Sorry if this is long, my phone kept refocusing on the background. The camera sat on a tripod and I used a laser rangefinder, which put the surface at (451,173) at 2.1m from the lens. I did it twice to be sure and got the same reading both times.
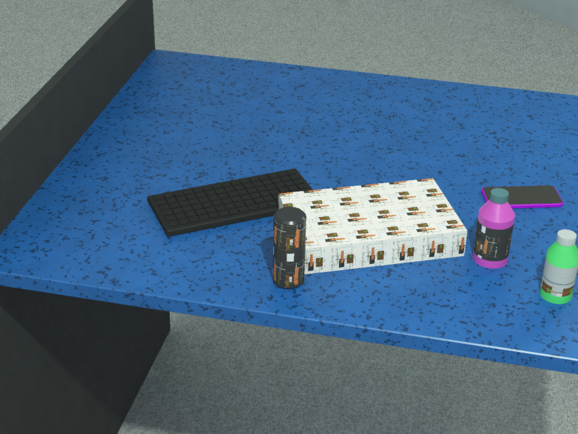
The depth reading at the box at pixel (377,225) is 1.8m.
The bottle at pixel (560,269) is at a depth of 1.7m.
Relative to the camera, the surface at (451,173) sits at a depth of 2.1m.
